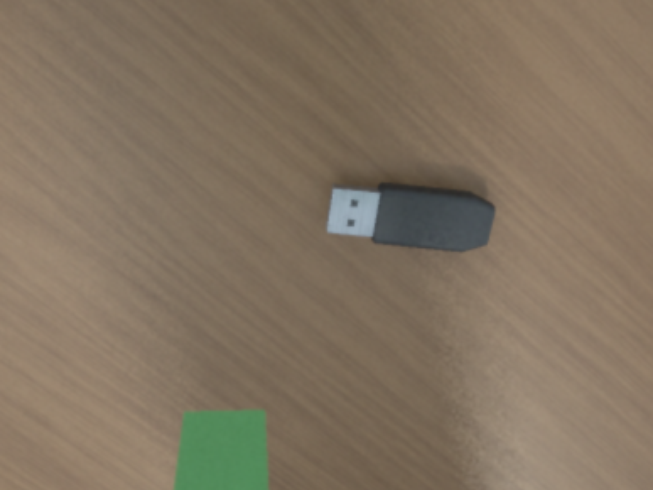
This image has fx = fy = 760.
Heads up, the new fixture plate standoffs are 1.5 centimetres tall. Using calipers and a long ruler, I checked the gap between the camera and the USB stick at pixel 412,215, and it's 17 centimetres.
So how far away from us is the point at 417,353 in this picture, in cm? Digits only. 19.2
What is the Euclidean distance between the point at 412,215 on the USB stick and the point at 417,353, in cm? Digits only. 4
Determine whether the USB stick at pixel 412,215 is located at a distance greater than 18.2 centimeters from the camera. No.
